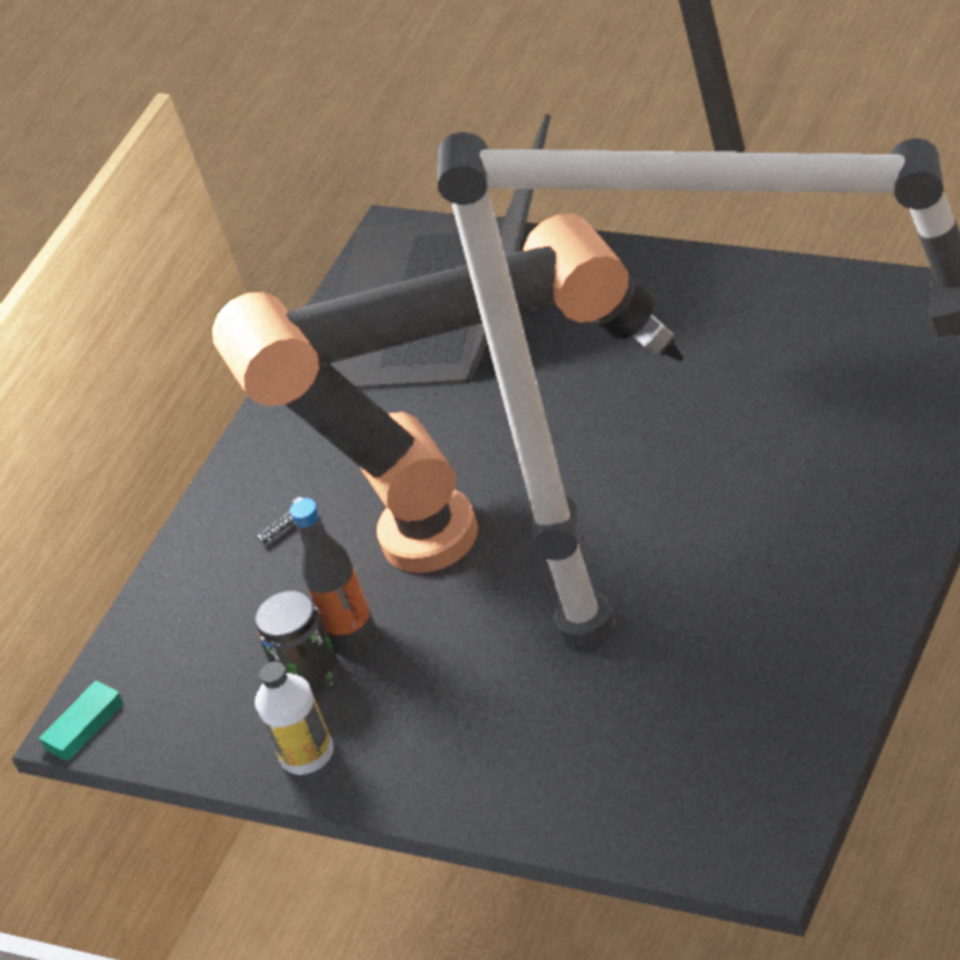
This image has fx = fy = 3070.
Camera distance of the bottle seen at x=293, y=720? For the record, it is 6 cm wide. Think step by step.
Real size = 6.0 cm (given)
Edges: (265, 728), (316, 706)
Apparent size = √((316 − 265)² + (728 − 706)²) = 56 px
Distance from the camera = focal length × real size / apparent size = 3070 × 6.0 / 56 = 328.9 cm
